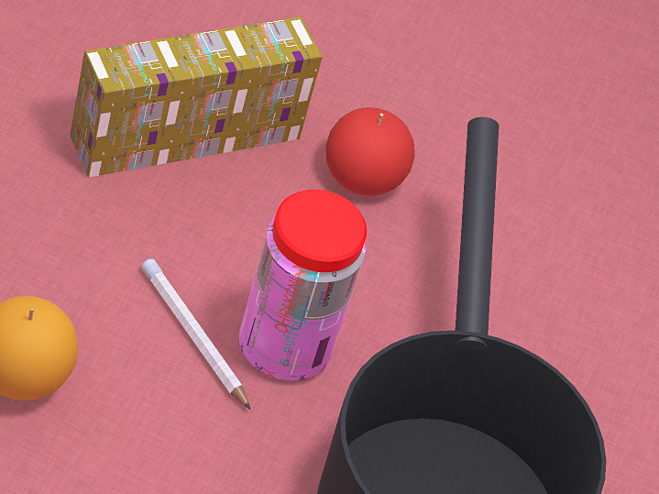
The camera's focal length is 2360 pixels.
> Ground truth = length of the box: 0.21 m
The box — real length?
I'll go with the given 0.21 m.
